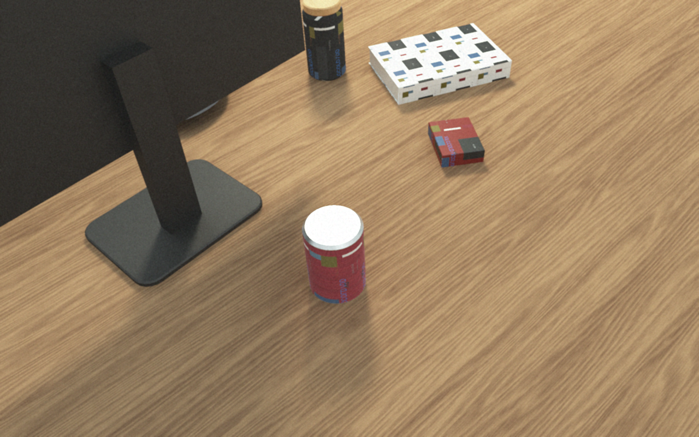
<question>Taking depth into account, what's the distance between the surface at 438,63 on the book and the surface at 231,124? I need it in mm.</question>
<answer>385 mm.</answer>
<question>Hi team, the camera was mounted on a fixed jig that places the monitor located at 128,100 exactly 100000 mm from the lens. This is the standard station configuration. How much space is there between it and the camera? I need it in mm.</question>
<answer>Roughly 736 mm. The 100000 mm figure must have the wrong number or unit.</answer>
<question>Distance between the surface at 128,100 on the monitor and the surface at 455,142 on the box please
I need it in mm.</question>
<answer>494 mm.</answer>
